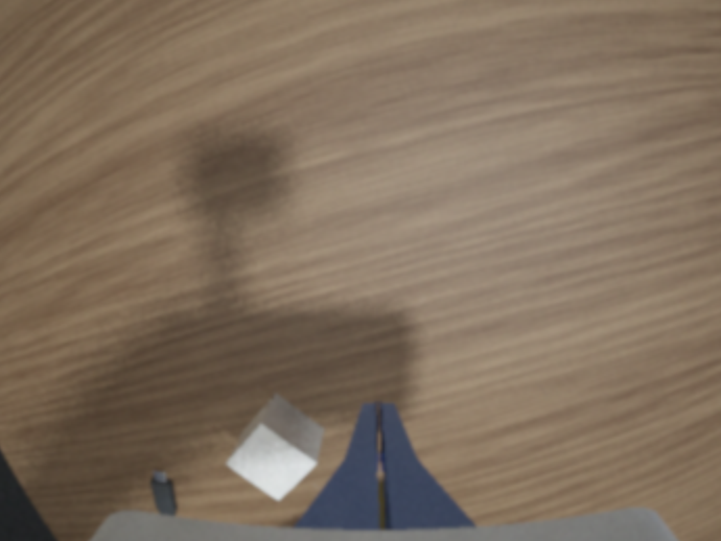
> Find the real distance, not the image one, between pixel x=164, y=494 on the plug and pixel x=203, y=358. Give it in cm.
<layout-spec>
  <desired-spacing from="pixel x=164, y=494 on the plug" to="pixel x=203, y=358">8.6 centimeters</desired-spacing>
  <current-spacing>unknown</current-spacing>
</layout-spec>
9.3 centimeters
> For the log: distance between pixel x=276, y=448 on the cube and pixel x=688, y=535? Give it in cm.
29.8 centimeters
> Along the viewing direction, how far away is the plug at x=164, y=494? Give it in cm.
22.3 centimeters
